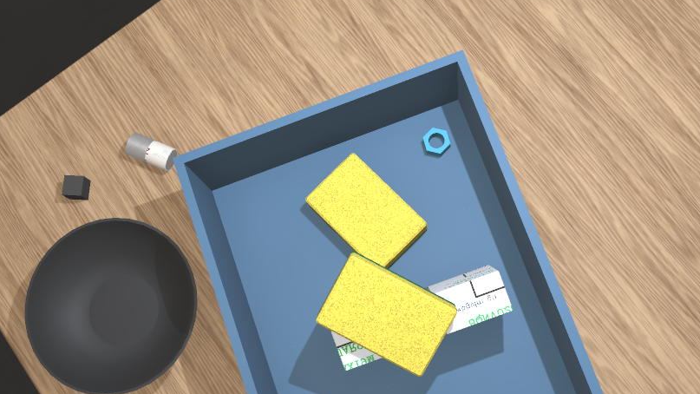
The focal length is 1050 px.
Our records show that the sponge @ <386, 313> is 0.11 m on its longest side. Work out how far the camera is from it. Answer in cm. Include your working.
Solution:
Physical size ≈ 11.0 cm (your figure)
Edge pixels: (333, 285), (440, 342)
Apparent size = √((440 − 333)² + (342 − 285)²) = 121 px
Distance from the camera = focal length × physical size ÷ apparent size = 1050 × 11.0 ÷ 121 = 95.5 cm
